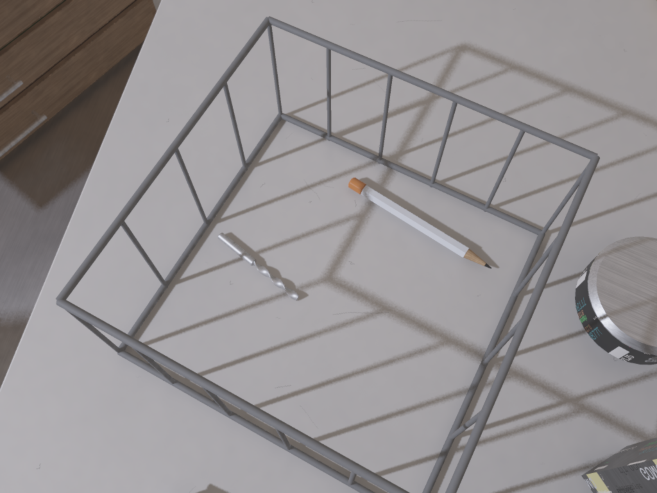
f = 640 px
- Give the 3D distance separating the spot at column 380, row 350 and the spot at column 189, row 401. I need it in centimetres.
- 13.6 cm
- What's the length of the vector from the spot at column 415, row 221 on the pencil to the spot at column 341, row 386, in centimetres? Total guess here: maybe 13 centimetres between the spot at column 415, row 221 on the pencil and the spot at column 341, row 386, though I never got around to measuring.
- 13.4 cm
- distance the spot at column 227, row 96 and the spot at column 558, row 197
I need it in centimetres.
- 26.4 cm
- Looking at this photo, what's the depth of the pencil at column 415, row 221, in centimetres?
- 48.2 cm
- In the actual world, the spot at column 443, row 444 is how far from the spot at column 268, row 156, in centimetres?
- 25.5 cm
